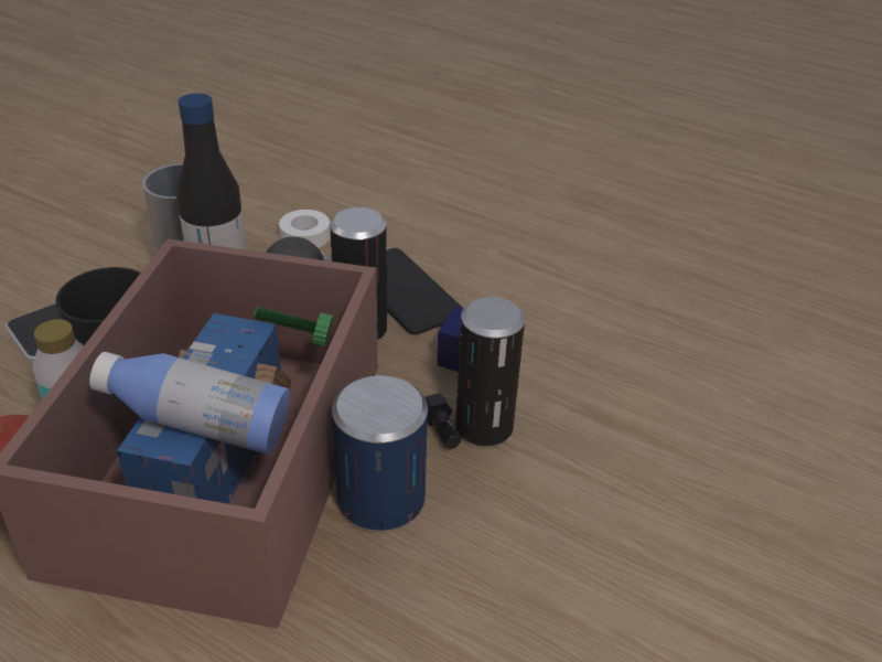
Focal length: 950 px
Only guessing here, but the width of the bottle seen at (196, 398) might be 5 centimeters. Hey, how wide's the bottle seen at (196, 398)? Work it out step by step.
Distance ≈ 70.0 cm
Opposite edges: (179, 428), (197, 363)
Size in pixels = √((197 − 179)² + (428 − 363)²) = 67 px
Physical size = distance × size in pixels / focal length = 70.0 × 67 / 950 = 4.9 cm
